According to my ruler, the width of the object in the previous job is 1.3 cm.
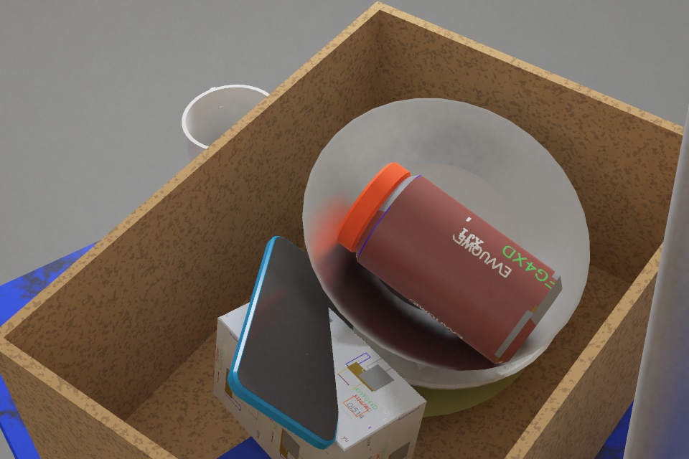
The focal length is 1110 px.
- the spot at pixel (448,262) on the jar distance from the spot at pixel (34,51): 181 cm.
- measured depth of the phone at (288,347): 67 cm.
